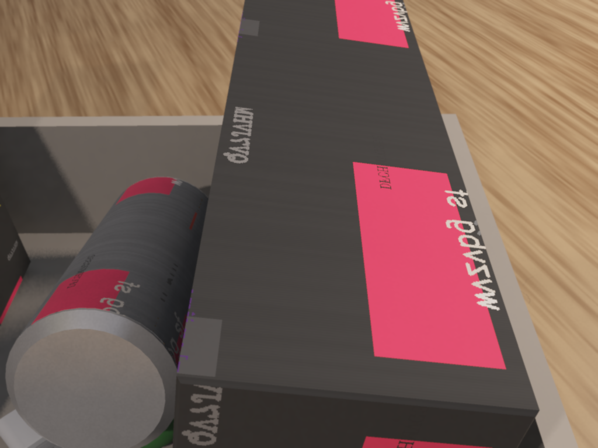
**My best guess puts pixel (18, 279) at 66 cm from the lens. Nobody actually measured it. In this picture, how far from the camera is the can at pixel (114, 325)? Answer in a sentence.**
In camera coordinates, the can at pixel (114, 325) has a depth of 19.7 cm.

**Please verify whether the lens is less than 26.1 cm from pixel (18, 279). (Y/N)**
N.

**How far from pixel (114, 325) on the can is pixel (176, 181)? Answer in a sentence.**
Measured point to point, pixel (114, 325) on the can and pixel (176, 181) are 12.3 cm apart.

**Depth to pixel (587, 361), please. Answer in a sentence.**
The distance from the camera to pixel (587, 361) is 32.5 cm.

